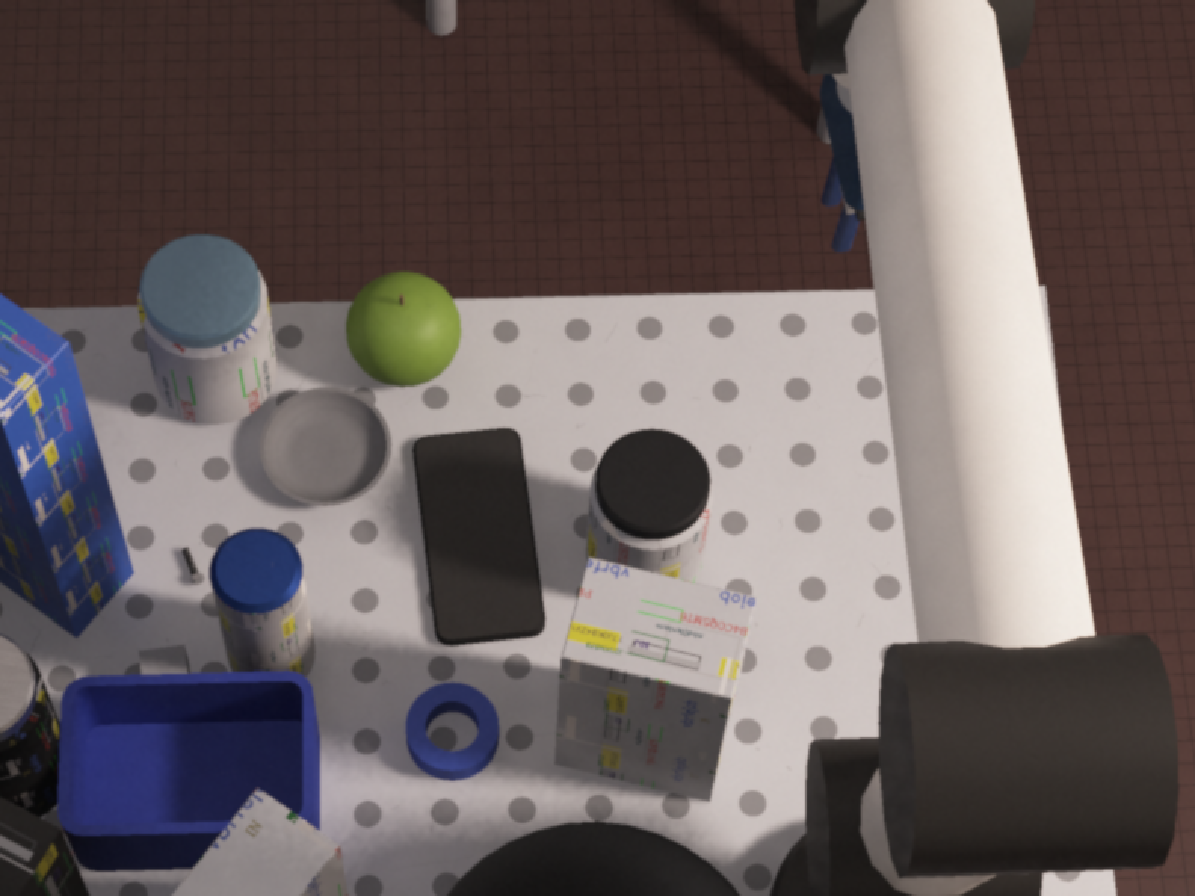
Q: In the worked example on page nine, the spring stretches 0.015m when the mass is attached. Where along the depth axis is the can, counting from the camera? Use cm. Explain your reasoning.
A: Actual size ~ 5.2 cm
Opposite edges: (216, 611), (307, 598)
Size in pixels = sqrt((307 - 216)**2 + (611 - 598)**2) = 92 px
Focal length ~ 2930 px
Distance from the camera = focal length * actual size / size in pixels = 2930 * 5.2 / 92 = 165.6 cm
